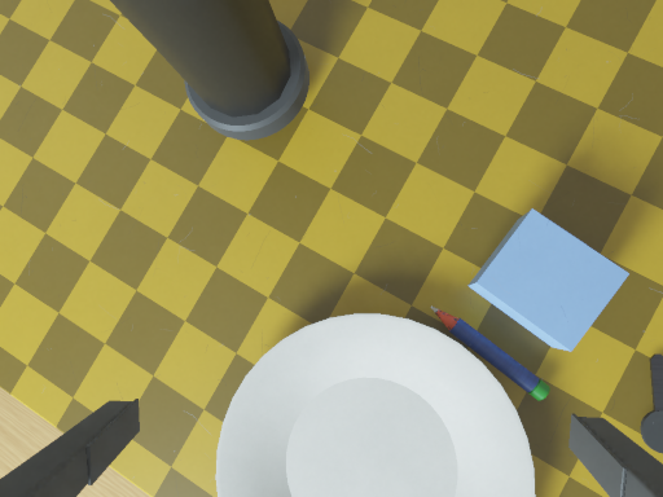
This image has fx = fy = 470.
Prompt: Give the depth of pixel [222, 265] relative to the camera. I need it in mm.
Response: Roughly 338 mm.

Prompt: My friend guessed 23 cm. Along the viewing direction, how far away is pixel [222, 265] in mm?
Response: Around 338 mm.

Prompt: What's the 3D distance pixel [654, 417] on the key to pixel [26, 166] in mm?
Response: Around 476 mm.

